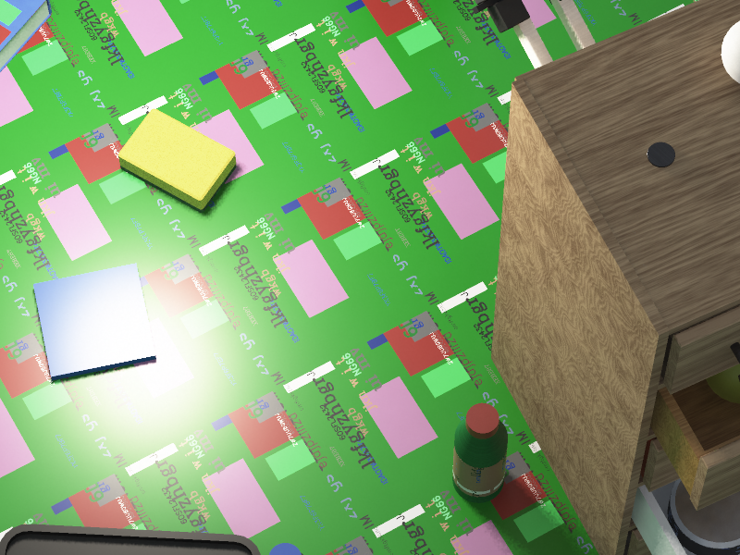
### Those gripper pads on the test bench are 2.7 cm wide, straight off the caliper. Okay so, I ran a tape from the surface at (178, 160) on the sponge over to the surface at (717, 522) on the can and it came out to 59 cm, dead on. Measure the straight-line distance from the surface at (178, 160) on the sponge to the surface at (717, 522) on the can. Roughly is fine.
59 cm

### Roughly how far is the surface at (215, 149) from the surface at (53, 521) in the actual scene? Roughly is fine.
36 cm

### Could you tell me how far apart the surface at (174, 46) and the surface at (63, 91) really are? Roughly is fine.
Straight line: 11 cm.

